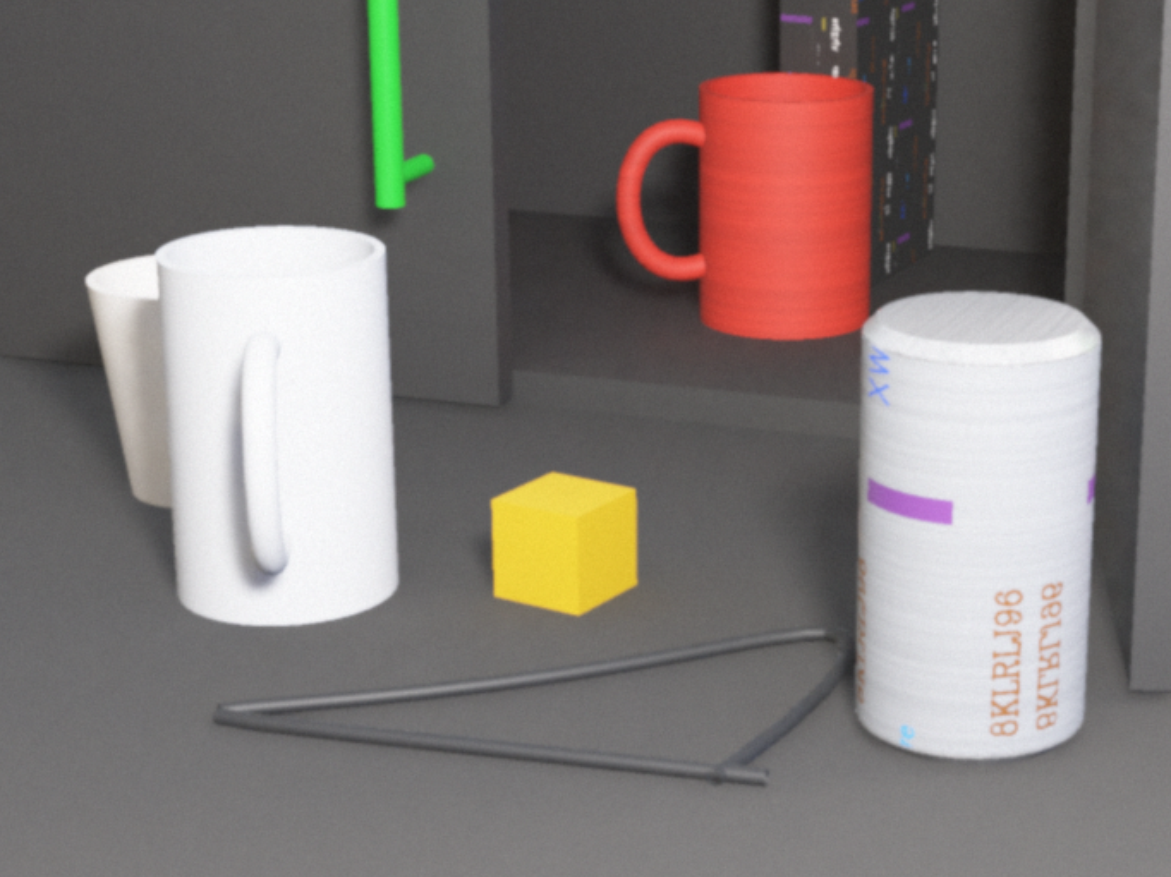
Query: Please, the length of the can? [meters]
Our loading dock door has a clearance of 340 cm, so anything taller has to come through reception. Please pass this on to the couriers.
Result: 0.132 meters.
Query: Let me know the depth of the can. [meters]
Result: 0.704 meters.
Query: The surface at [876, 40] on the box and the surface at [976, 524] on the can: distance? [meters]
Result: 0.501 meters.
